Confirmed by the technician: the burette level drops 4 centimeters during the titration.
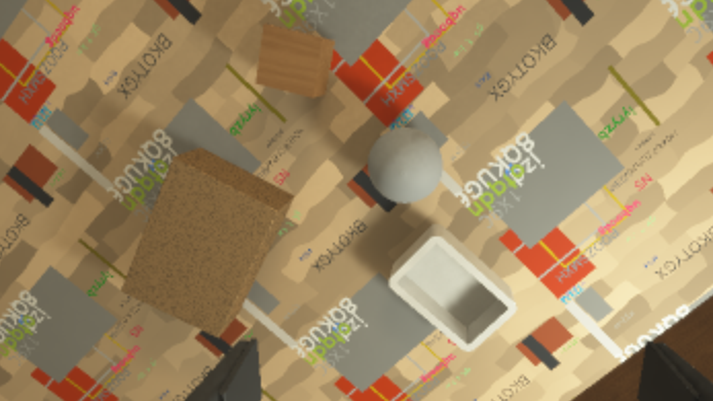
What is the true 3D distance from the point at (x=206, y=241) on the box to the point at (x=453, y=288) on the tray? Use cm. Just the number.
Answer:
21
